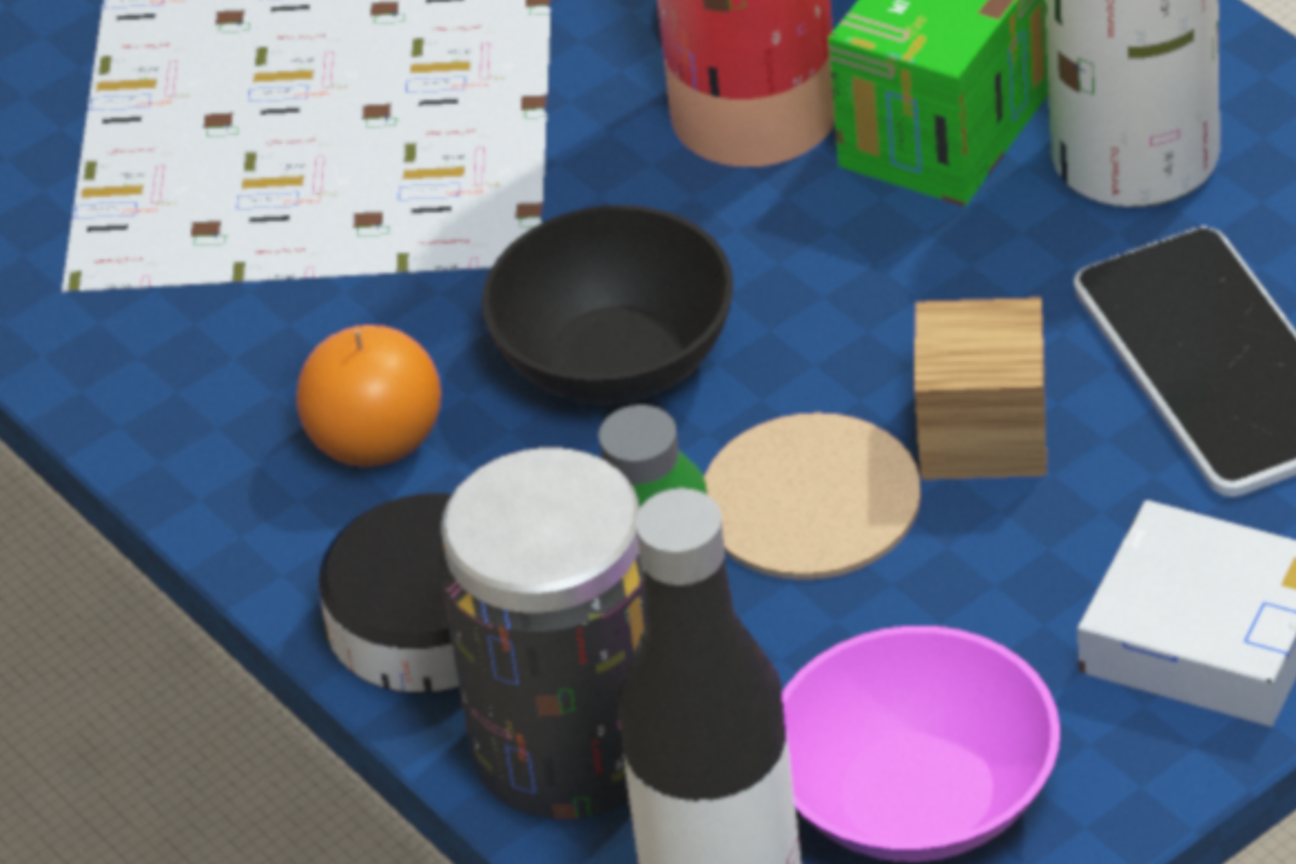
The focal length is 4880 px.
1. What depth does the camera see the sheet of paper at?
Around 2.24 m.
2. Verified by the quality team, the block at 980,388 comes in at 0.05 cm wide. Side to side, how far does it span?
I think there's been a mix-up: it looks like 0.05 m, not 0.05 cm.
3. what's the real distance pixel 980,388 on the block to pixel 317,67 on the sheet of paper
It's about 0.41 m.
